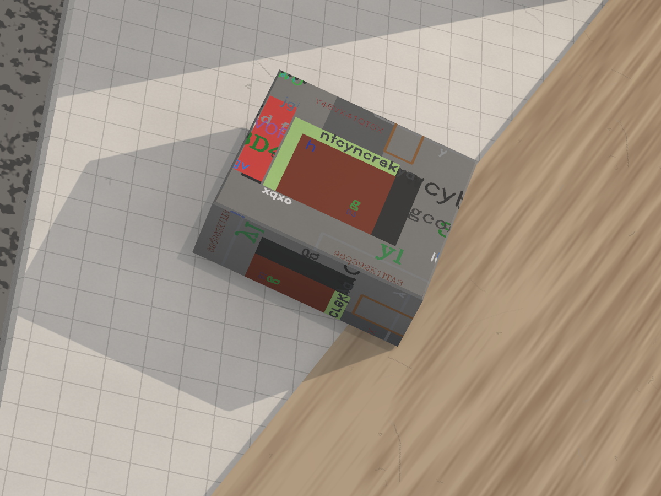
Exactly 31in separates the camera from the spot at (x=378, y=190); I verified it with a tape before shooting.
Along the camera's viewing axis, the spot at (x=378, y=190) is 31in out.
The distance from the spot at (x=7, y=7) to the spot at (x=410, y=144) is 41.1in.
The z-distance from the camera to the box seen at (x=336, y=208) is 30.6in.
